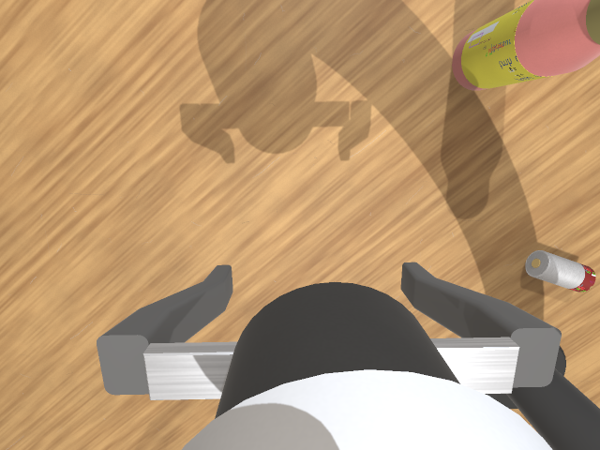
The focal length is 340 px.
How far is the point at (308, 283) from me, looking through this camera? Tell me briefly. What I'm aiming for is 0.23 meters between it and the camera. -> 0.322 meters.
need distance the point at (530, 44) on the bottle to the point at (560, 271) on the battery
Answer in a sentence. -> I get 0.209 meters.
